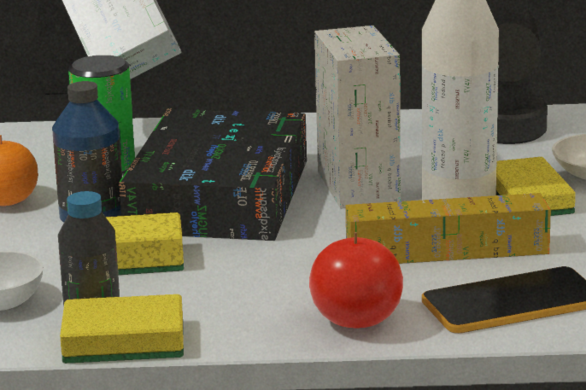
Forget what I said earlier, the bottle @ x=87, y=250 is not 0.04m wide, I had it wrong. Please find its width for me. Approx. 0.05m
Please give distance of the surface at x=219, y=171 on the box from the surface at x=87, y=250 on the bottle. Approx. 0.24m
